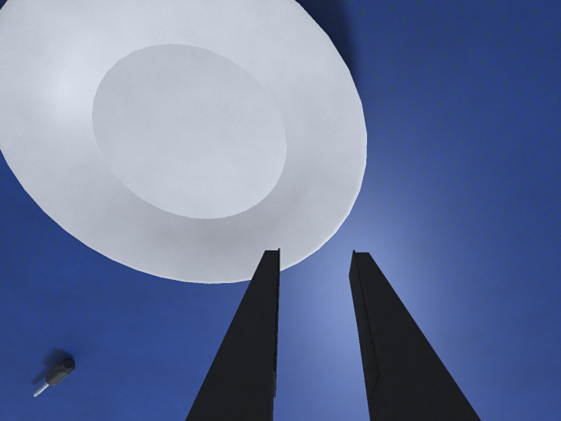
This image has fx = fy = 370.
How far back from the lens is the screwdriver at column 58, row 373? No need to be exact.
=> about 37 cm
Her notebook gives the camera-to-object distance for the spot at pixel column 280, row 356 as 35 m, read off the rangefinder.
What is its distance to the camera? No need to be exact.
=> 35 m can't be right. It looks like about 35 cm.
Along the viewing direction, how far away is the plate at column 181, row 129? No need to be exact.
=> about 20 cm
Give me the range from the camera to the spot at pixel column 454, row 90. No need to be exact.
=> about 19 cm
